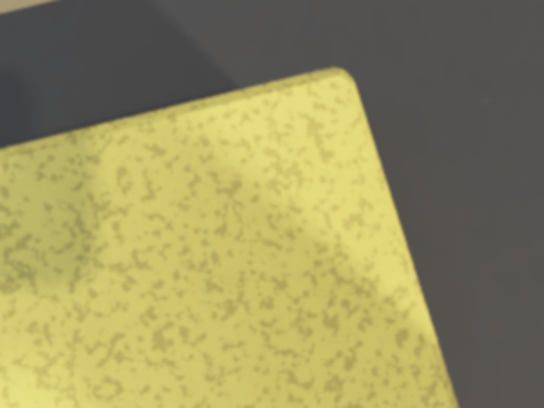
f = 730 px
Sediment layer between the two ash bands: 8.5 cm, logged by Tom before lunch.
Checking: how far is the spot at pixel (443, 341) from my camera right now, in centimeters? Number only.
15

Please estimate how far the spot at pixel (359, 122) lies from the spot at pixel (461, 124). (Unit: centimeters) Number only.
5.5

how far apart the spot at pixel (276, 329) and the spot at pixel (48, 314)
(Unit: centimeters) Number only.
3.2

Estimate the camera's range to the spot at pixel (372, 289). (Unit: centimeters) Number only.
10.7

